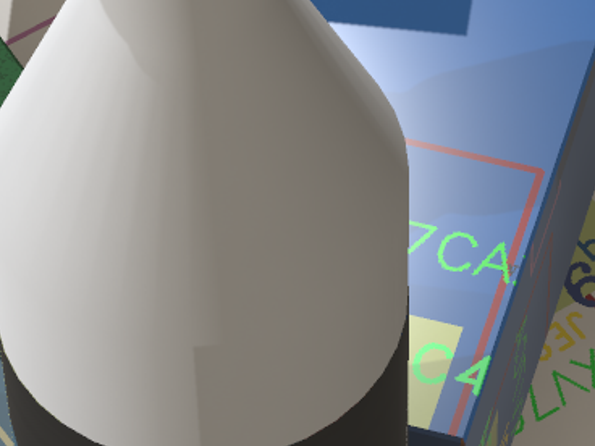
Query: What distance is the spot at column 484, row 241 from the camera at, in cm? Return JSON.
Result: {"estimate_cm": 83.7}
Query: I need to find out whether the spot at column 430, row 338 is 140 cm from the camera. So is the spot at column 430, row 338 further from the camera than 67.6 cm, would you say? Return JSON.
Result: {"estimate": true}
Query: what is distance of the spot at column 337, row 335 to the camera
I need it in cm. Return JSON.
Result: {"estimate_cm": 68.3}
